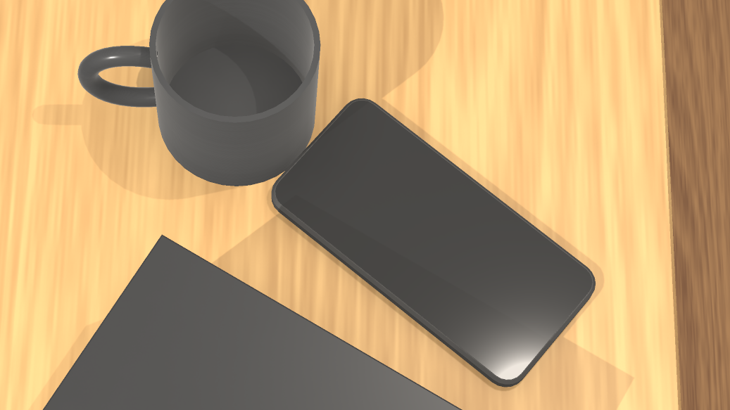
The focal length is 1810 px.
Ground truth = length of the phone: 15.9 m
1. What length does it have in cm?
That 15.9 m doesn't fit this picture. I'd estimate 15.9 centimeters.
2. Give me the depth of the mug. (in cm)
Approximately 93.3 centimeters.
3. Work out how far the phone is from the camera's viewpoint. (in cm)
Approximately 90.3 centimeters.
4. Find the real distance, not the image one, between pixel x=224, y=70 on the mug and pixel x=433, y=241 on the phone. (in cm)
Approximately 14.2 centimeters.
